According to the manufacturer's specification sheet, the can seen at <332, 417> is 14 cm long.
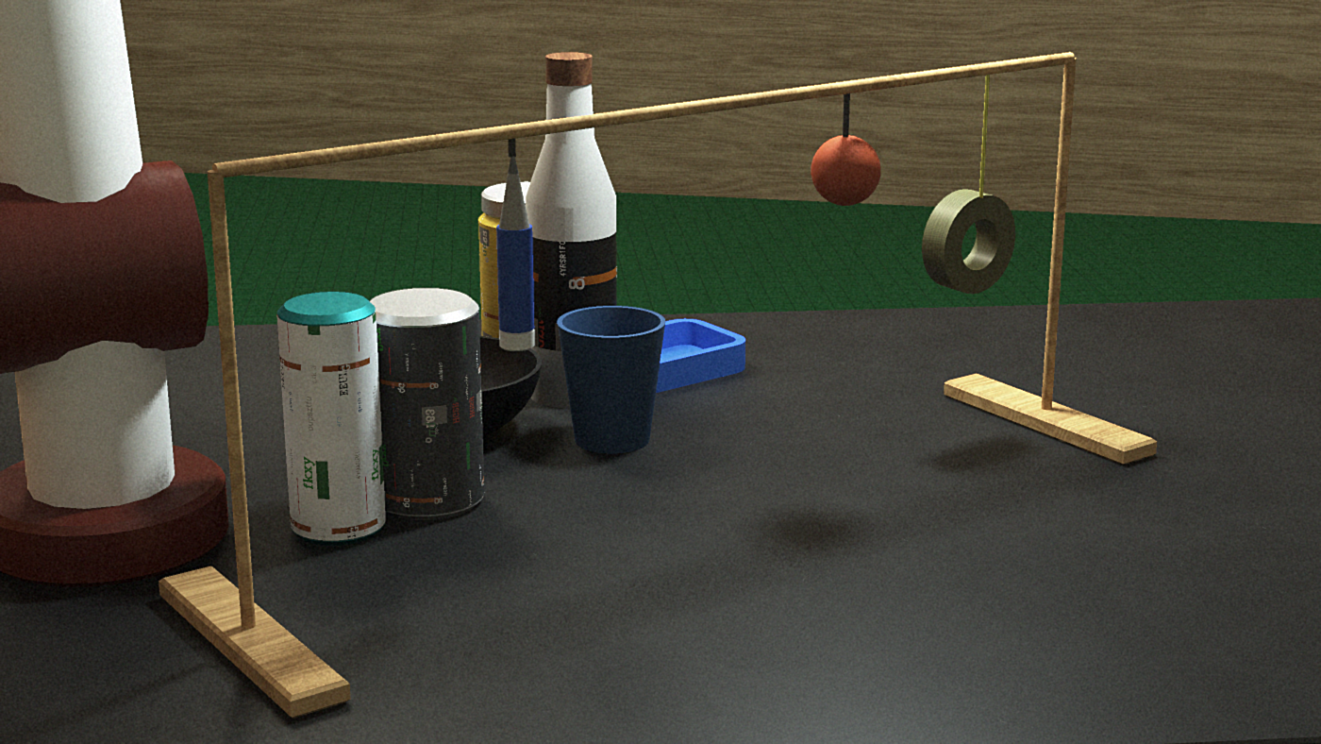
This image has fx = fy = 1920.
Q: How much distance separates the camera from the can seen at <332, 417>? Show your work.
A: Physical size: about 14.0 cm (given)
Edge pixels: (325, 292), (337, 544)
Size in pixels = sqrt((337 - 325)^2 + (544 - 292)^2) = 252 px
Depth = focal length * physical size / size in pixels = 1920 * 14.0 / 252 = 106.7 cm
